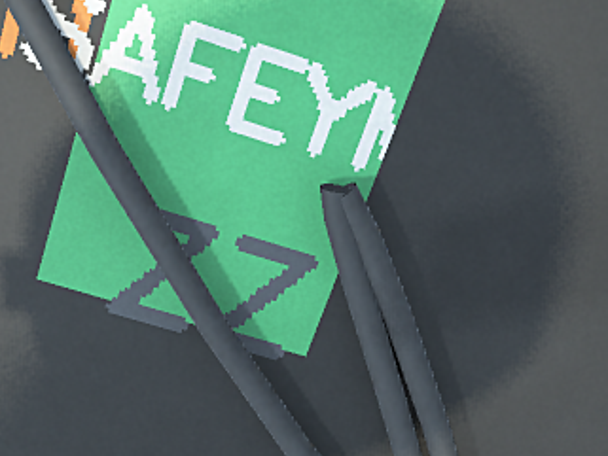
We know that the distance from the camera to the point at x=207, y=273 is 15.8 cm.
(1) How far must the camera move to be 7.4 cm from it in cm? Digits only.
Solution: 8.4
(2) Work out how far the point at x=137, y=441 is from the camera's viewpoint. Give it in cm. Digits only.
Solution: 16.8
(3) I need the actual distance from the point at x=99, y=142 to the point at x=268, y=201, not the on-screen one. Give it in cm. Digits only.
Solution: 2.8
